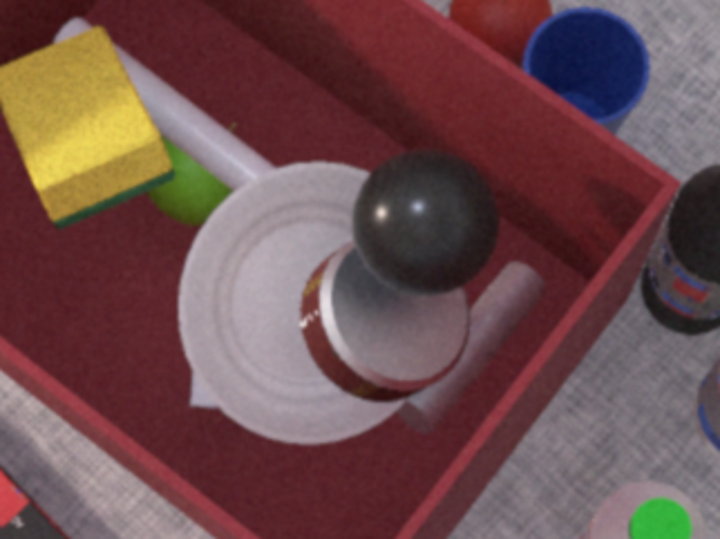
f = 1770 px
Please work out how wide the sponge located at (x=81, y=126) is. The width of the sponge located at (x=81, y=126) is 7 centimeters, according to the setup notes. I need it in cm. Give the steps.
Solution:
Physical size = 7.0 cm (given)
Answer: 7.0 cm
